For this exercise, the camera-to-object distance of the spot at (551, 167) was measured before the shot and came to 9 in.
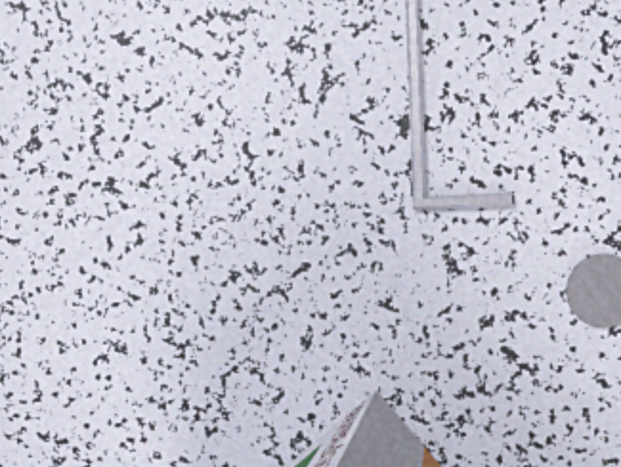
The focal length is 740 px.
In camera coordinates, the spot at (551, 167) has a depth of 9 in.
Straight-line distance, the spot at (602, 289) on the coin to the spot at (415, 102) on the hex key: 3 in.
